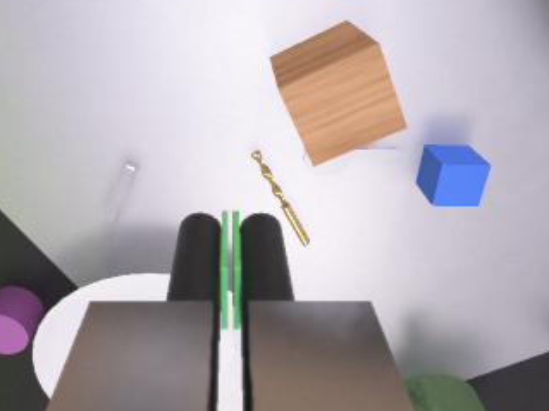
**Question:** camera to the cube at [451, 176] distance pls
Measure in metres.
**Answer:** roughly 0.228 metres

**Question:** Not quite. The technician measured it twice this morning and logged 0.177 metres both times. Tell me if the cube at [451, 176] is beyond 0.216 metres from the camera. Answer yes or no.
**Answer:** no

